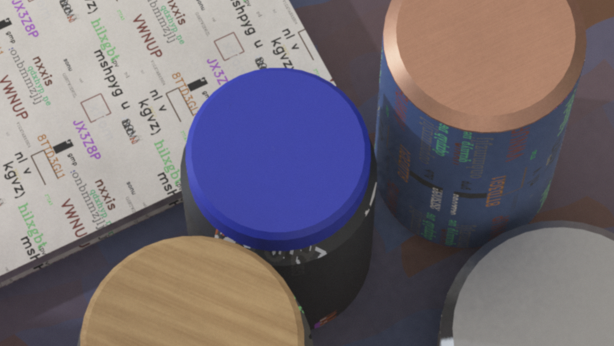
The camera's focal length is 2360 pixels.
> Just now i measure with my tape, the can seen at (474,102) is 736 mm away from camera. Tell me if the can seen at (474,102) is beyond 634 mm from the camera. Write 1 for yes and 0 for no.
1
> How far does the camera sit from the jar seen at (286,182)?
746 mm
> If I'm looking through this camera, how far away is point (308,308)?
804 mm
